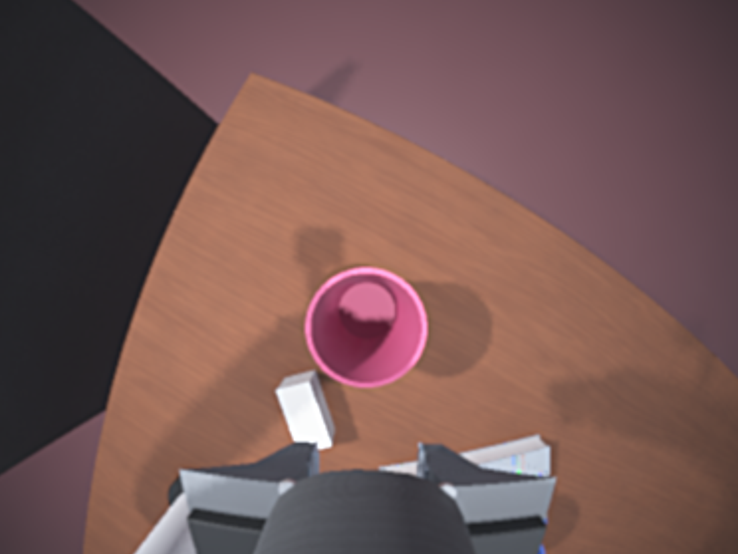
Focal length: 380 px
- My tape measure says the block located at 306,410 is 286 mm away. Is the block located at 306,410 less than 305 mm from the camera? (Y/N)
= Y
